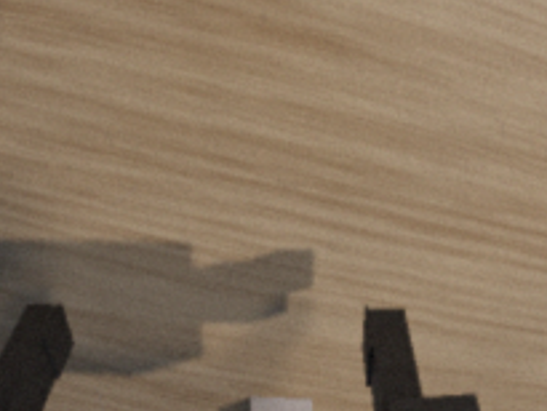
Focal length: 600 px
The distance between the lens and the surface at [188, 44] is 6.4 inches.
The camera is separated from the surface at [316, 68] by 6.4 inches.
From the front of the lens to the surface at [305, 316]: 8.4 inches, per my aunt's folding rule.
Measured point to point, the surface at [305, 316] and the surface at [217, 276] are 1.4 inches apart.
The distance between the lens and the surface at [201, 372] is 9.2 inches.
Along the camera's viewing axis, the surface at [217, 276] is 8.1 inches out.
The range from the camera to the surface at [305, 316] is 8.4 inches.
